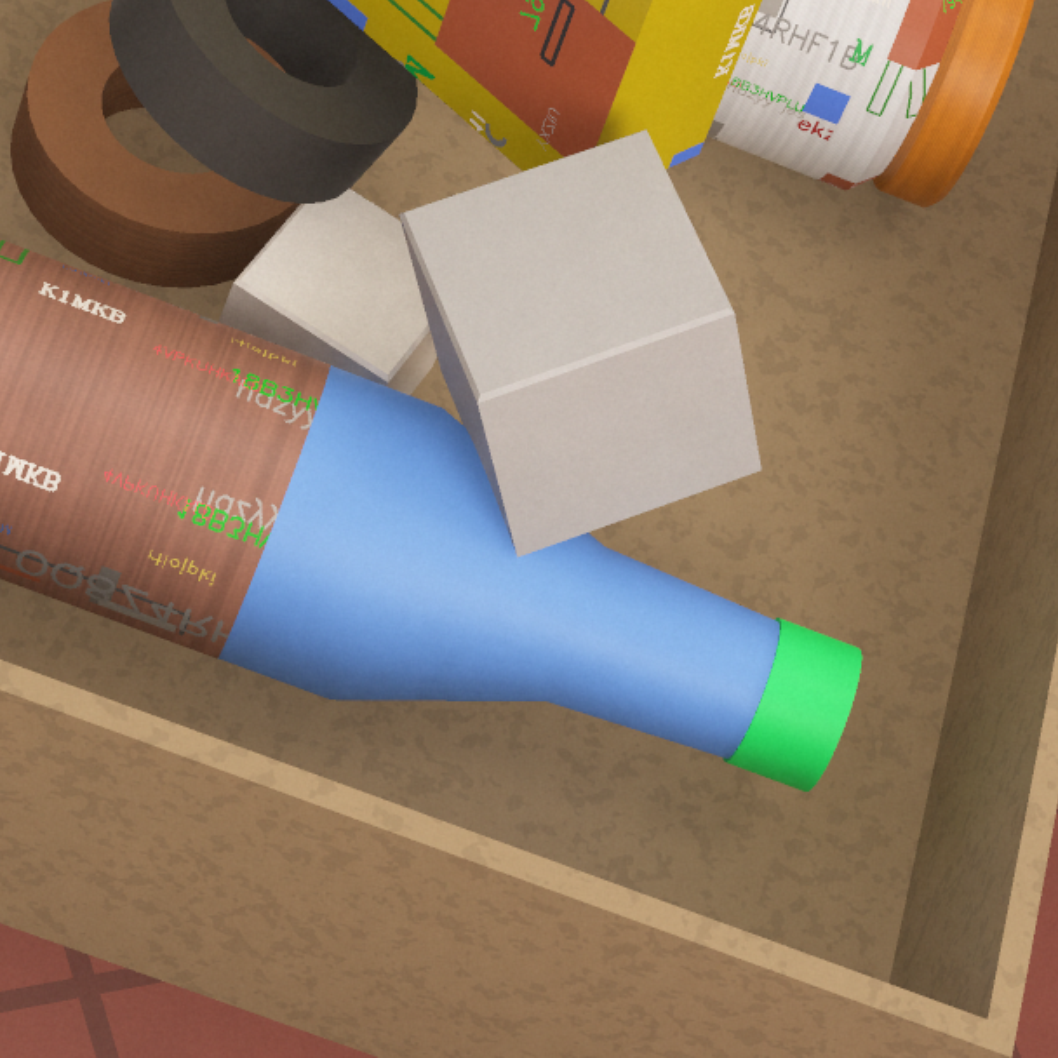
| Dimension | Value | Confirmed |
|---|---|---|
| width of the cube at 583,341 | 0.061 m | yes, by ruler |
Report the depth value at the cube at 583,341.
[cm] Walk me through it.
True size ≈ 6.1 cm (your figure)
Endpoints: (449, 388), (723, 291)
Size in the image = √((723 − 449)² + (388 − 291)²) = 291 px
Focal length ≈ 3900 px
Distance from the camera = focal length × true size ÷ size in the image = 3900 × 6.1 ÷ 291 = 81.8 cm
